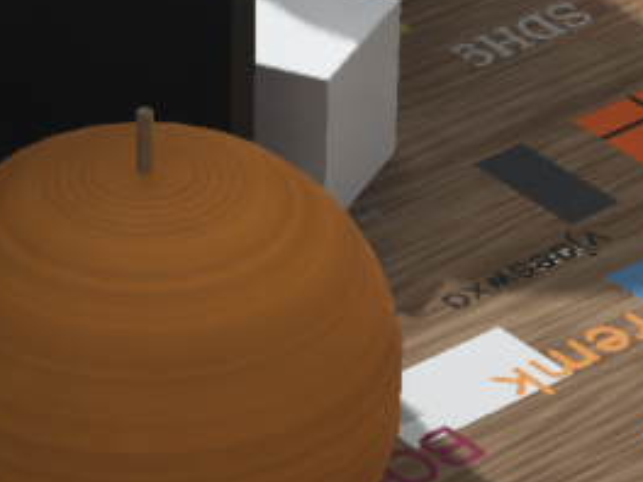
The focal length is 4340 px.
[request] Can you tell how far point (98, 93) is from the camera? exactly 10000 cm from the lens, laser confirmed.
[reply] 10000 cm can't be right. It looks like about 78 cm.
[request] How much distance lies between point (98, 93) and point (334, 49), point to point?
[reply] Approximately 4.5 cm
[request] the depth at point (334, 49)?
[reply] Approximately 76.7 cm
